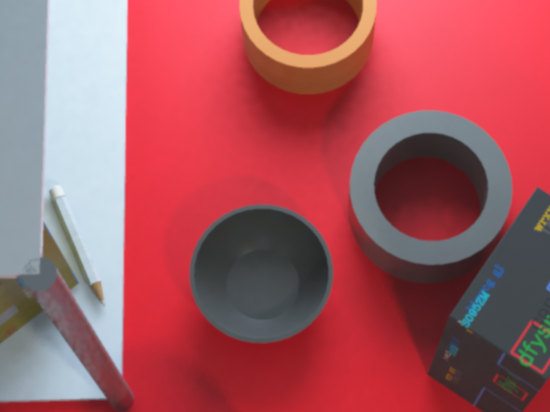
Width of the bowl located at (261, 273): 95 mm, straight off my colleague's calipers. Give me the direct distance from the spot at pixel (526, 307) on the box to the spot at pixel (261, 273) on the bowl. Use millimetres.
236

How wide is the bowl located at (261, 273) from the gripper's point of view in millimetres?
95

